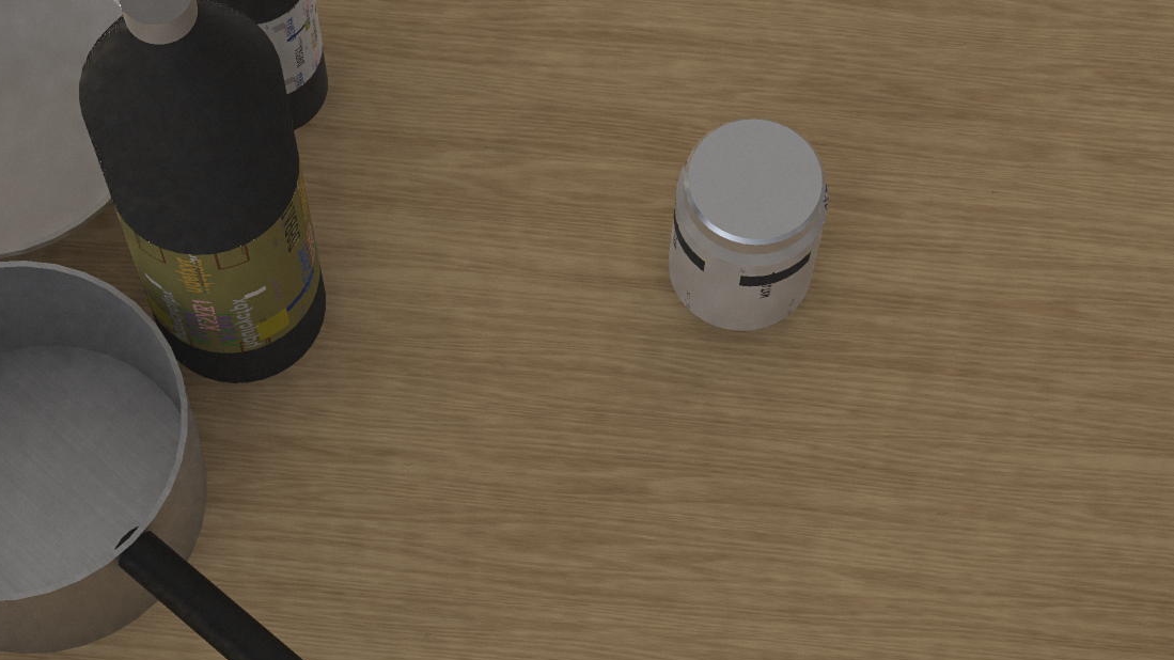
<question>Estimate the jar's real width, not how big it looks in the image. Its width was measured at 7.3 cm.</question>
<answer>7.3 cm</answer>
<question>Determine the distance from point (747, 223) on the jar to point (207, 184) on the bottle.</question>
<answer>~27.3 cm</answer>
